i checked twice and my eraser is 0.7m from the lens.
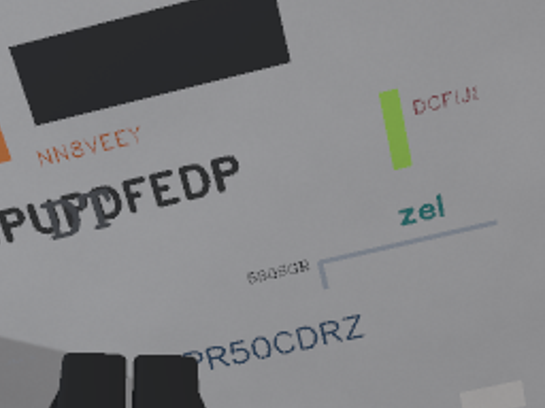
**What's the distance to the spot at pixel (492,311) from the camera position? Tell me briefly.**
It's about 0.286m away.

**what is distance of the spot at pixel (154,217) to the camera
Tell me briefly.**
About 0.268m.

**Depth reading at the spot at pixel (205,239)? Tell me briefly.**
Around 0.271m.

